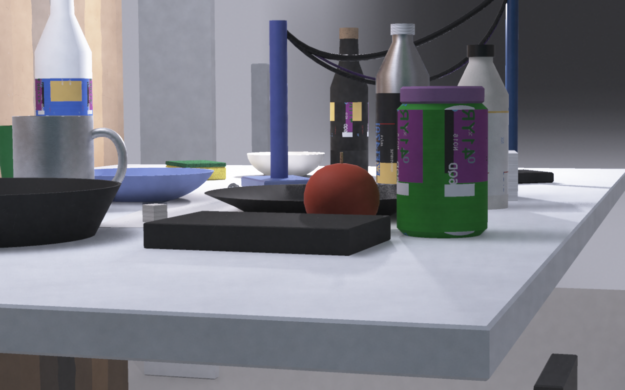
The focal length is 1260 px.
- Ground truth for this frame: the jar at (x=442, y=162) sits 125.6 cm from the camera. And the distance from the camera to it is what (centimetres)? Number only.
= 125.6
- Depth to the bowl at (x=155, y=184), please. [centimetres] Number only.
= 170.2
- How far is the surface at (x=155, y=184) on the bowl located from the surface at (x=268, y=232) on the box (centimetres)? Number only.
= 57.3
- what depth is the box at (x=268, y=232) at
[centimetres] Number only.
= 115.8
